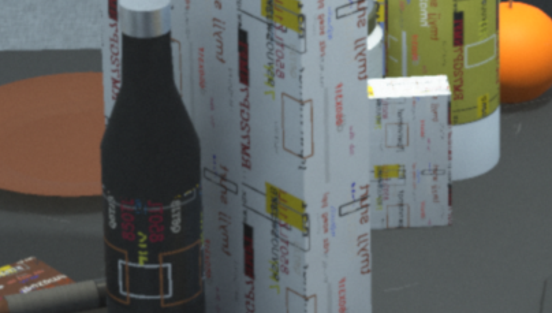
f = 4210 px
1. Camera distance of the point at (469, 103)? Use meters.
Roughly 2.76 m from the viewpoint.
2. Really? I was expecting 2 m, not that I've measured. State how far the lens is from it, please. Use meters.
Roughly 2.76 m.
